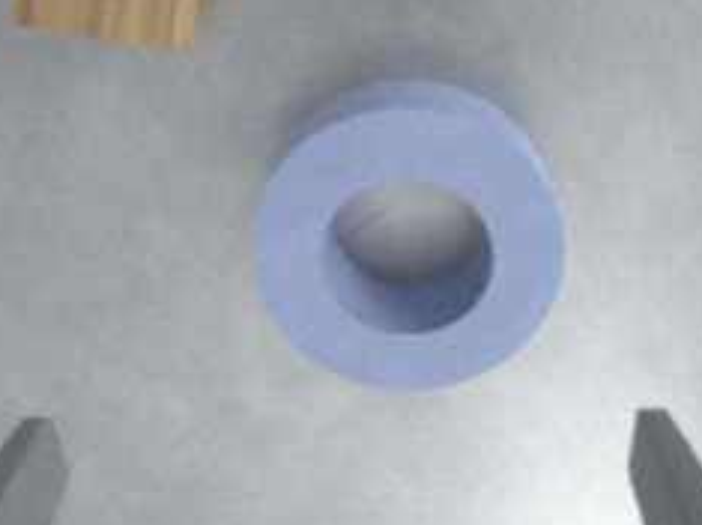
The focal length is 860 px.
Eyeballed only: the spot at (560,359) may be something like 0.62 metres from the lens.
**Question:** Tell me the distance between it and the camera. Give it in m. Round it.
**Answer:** 0.19

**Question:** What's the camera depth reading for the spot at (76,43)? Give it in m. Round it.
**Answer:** 0.16

